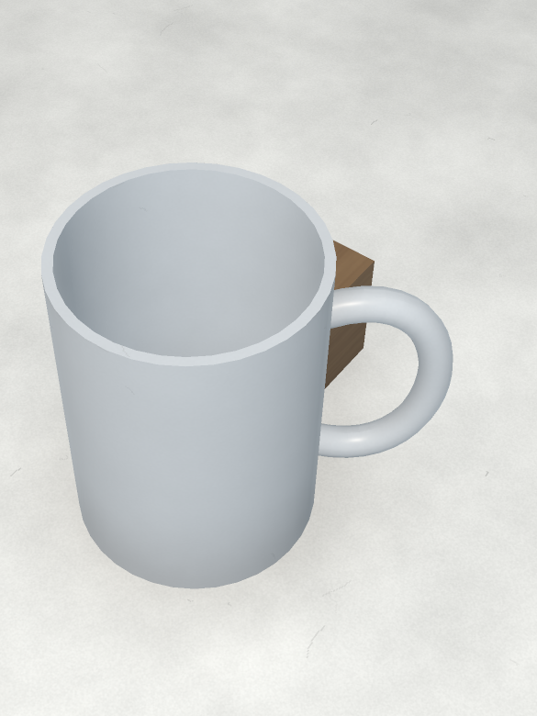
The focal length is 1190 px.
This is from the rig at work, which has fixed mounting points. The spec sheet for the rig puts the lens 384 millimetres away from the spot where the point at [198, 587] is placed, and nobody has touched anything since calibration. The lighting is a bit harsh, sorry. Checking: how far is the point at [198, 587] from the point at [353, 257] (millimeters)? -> It comes to 129 mm.
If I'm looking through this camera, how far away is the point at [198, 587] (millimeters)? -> The camera is 384 mm from the point at [198, 587].
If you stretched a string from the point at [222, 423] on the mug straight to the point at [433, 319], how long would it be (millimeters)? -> 72 mm
